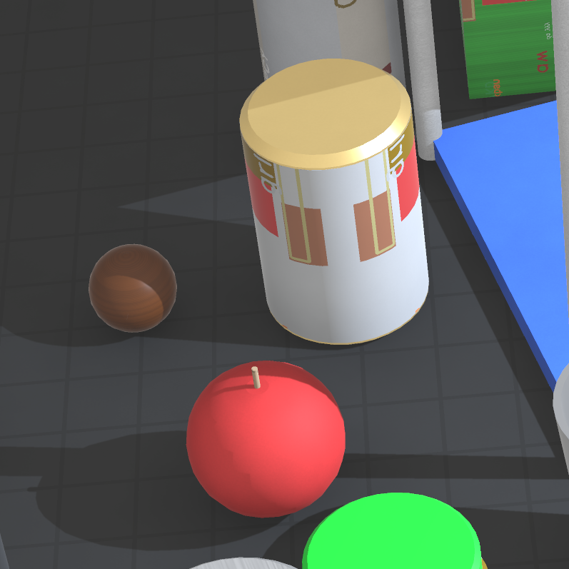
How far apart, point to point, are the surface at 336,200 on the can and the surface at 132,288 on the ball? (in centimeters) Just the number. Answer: 11.2
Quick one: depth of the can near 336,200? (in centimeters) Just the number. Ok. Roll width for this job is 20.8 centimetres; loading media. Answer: 114.8
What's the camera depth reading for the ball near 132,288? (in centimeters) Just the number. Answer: 120.4
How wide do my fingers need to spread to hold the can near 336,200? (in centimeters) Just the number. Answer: 7.3
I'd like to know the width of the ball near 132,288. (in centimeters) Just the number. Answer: 3.9
